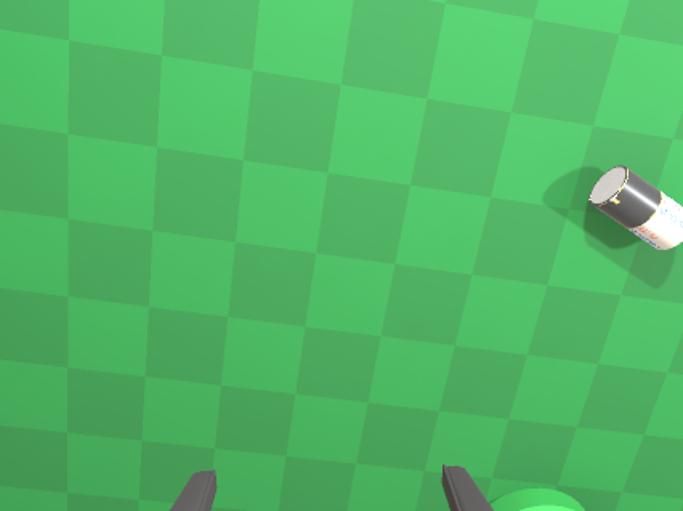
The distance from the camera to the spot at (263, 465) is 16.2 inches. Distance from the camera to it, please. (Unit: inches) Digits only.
16.2

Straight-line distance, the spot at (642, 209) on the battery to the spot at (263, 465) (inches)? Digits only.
12.6

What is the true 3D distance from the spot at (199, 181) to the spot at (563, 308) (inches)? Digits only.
10.5

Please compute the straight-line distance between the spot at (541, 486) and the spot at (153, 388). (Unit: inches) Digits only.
12.3

